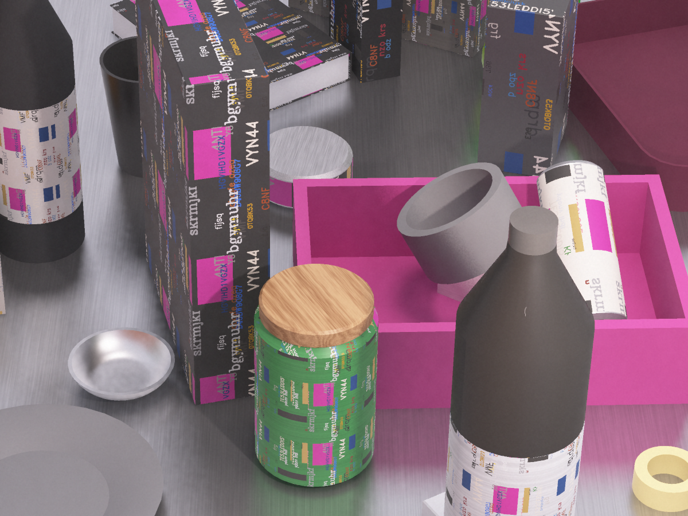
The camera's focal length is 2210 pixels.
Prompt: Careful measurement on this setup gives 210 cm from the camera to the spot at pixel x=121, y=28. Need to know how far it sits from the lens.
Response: 210 cm

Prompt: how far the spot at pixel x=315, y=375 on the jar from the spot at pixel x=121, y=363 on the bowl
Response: 23 cm

